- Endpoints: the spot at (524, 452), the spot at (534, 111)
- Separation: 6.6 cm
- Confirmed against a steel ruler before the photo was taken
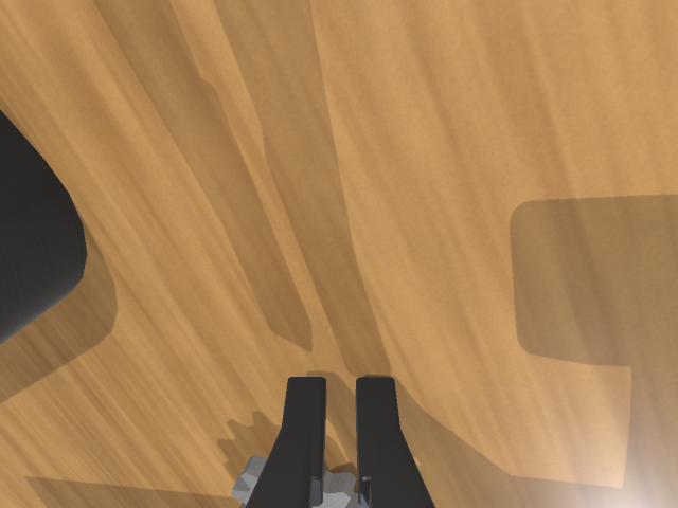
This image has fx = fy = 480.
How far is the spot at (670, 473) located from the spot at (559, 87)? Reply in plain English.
It comes to 7.3 cm.
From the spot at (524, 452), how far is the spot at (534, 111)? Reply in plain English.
I'll go with the given 6.6 cm.
